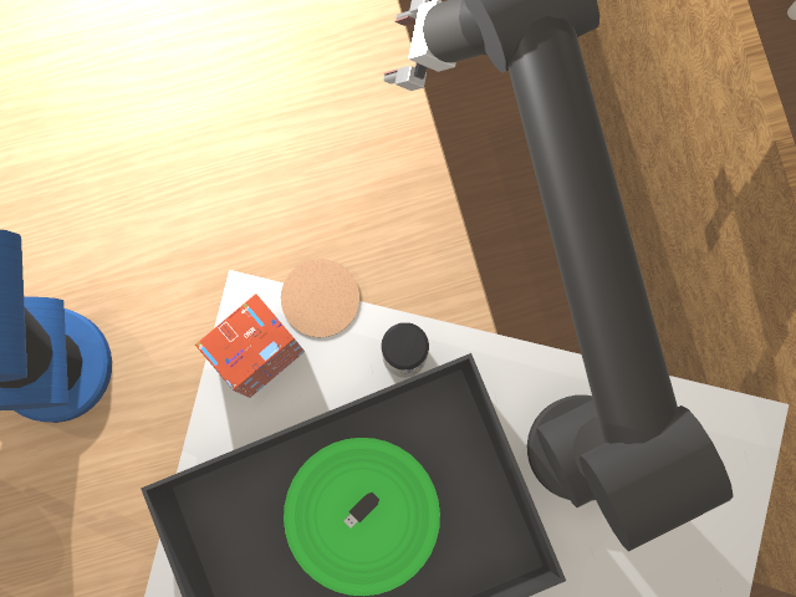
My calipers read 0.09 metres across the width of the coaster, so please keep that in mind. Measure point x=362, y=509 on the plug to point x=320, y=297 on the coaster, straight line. around 0.25 metres
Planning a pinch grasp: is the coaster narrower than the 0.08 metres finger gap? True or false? false
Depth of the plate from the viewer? around 1.52 metres
